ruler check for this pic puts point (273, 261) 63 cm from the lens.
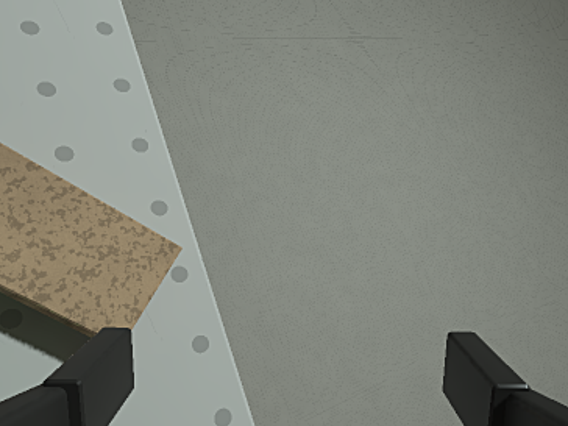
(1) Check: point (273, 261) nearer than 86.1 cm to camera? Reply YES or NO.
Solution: YES
